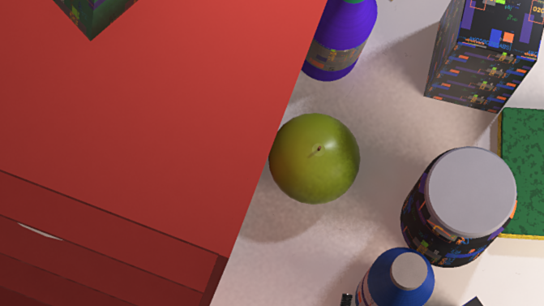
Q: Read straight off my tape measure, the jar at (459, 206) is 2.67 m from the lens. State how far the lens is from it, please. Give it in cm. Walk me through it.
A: Depth ≈ 267.0 cm (your figure)
Answer: 267.0 cm
